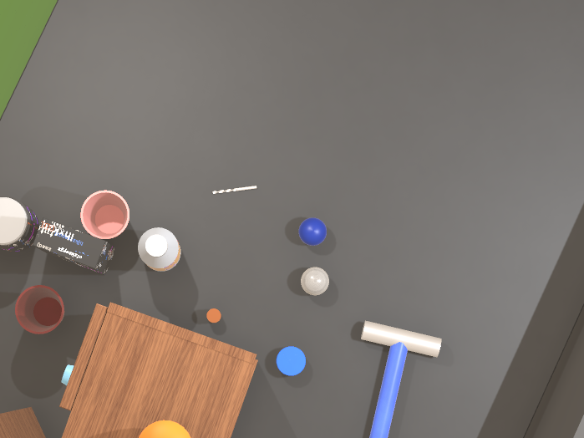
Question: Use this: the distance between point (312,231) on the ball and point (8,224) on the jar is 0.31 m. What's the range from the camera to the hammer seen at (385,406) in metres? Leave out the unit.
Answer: 1.85

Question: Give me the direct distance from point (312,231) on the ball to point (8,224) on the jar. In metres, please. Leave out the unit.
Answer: 0.31

